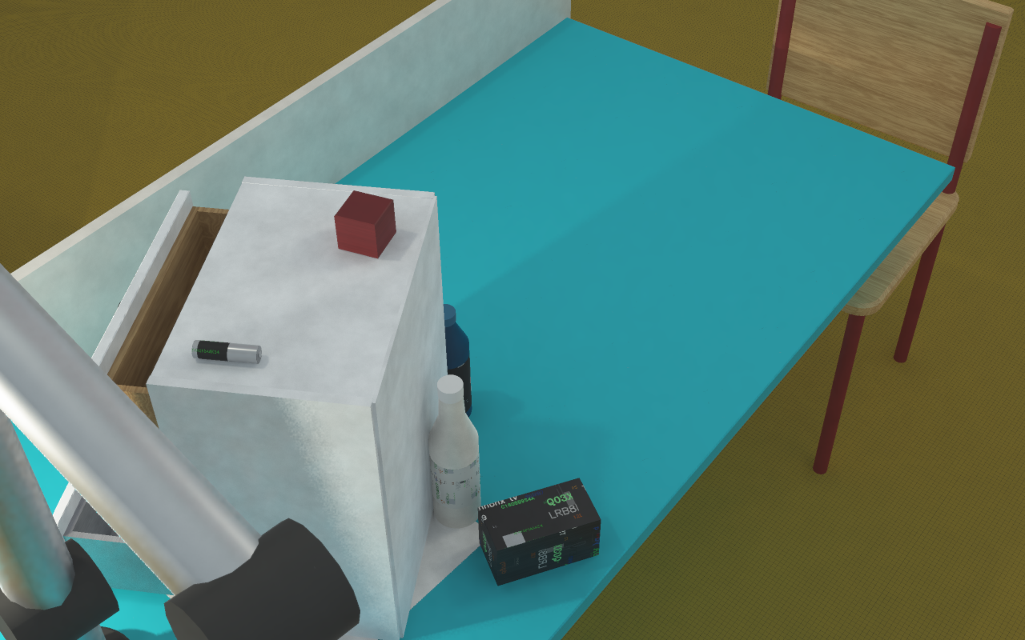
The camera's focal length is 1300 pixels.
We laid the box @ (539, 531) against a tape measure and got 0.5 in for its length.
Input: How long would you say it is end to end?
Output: About 0.5 ft, going by the photo. Is 0.5 in a typo?
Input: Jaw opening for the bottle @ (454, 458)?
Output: 0.2 ft
